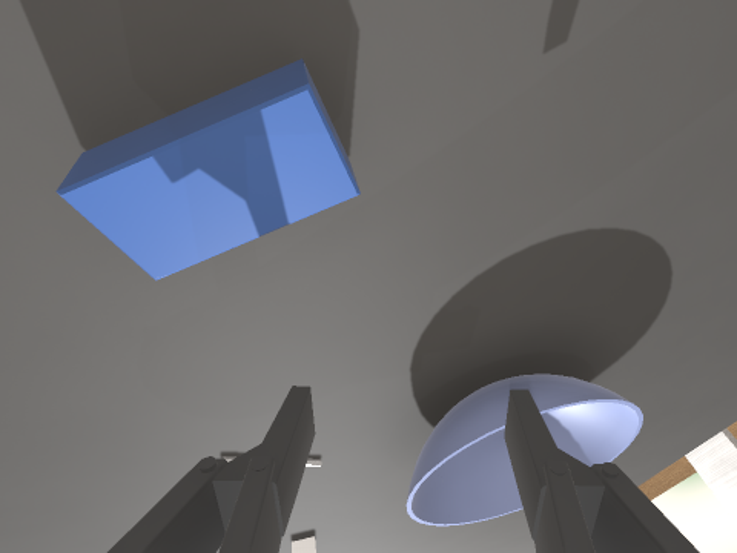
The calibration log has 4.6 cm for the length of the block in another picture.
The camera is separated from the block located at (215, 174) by 11.6 cm.
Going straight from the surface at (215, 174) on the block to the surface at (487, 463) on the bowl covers 30.2 cm.
